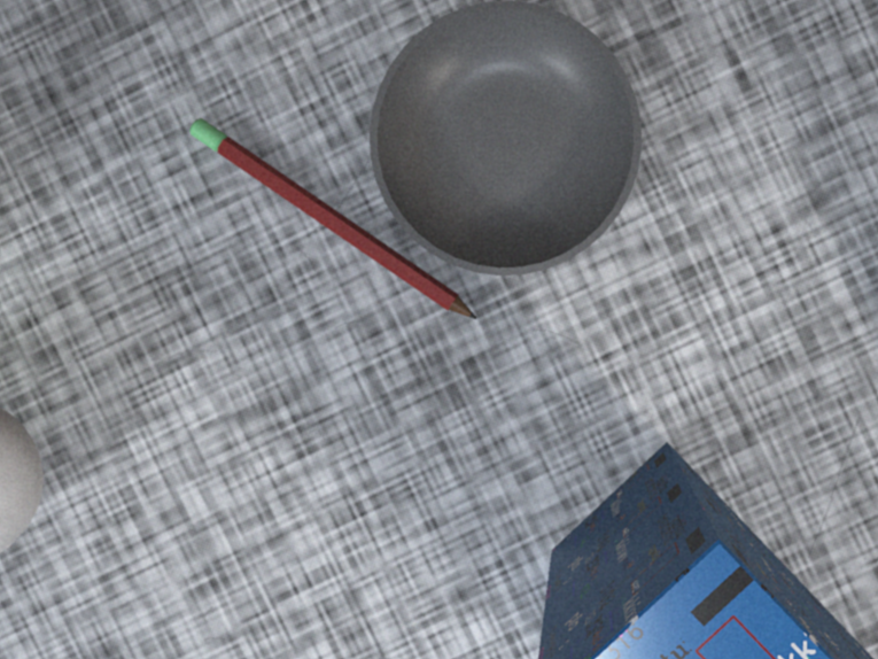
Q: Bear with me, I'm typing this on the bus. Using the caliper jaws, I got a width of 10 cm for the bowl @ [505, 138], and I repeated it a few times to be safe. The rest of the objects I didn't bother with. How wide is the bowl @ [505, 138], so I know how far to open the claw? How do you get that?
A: Real span = 10.0 cm (your figure)
Answer: 10.0 cm
